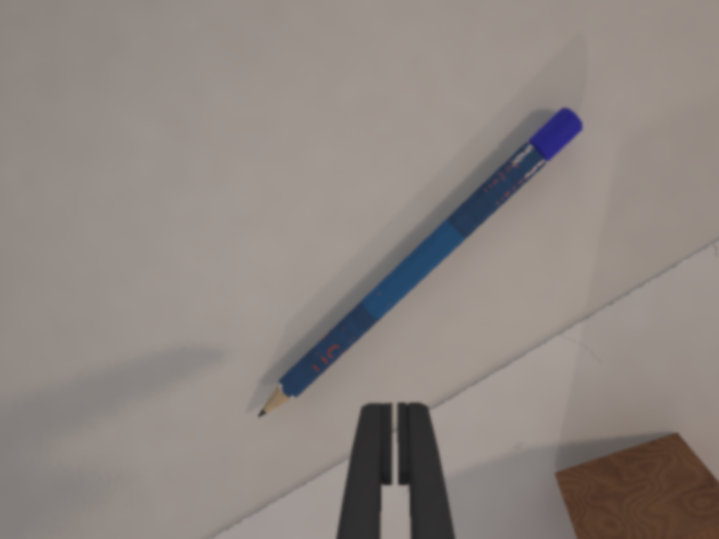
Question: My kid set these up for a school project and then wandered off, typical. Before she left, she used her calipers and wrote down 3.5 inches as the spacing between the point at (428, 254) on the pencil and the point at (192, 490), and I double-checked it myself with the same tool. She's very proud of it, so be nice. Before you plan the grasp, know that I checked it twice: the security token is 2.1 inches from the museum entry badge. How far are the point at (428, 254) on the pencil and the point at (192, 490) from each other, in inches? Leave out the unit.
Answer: 3.5

